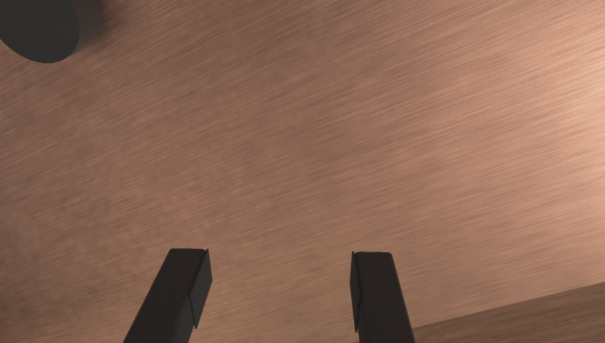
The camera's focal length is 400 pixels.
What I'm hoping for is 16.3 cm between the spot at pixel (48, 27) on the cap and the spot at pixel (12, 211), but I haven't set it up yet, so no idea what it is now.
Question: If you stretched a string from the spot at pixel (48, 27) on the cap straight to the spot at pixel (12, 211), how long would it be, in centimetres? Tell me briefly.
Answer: Straight line: 12.4 cm.

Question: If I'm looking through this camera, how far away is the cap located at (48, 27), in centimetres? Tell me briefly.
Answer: 15.5 cm from the camera.

